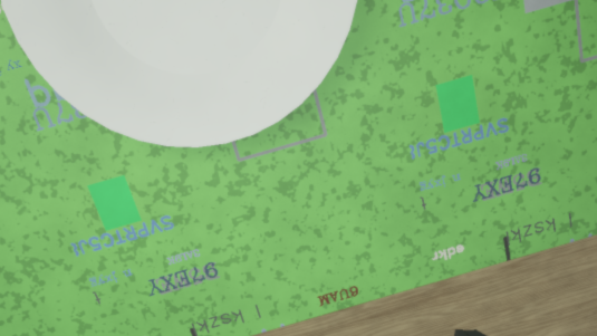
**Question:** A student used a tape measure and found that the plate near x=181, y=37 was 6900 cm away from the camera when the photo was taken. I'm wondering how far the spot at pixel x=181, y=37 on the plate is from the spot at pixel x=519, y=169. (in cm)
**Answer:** 29.3 cm.

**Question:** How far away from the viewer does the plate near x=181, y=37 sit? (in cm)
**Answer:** About 31.8 cm, going by the photo. Is 6900 cm a typo?

